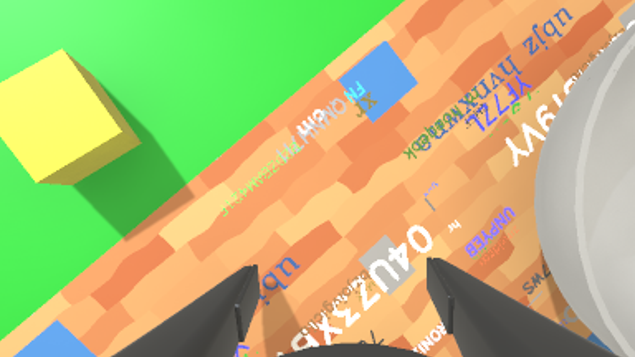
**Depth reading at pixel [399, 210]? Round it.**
Approx. 20 centimeters

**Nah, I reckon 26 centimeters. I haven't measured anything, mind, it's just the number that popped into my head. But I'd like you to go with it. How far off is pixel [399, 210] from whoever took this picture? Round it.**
Approx. 20 centimeters

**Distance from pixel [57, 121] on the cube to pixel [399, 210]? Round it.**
Approx. 14 centimeters

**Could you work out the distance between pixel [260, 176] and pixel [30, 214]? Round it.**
Approx. 9 centimeters

